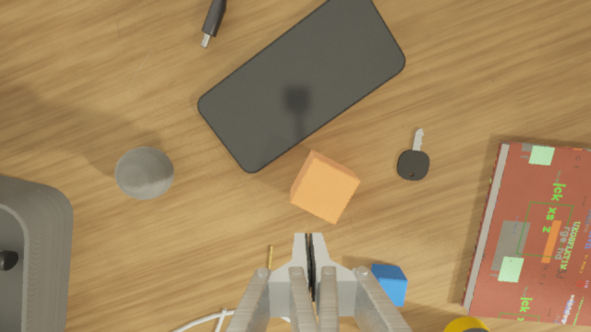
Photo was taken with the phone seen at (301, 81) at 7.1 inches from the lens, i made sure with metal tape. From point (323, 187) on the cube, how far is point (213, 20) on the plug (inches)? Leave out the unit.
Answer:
4.5
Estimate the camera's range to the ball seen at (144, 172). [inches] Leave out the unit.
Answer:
6.6
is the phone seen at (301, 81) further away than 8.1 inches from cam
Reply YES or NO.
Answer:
NO.
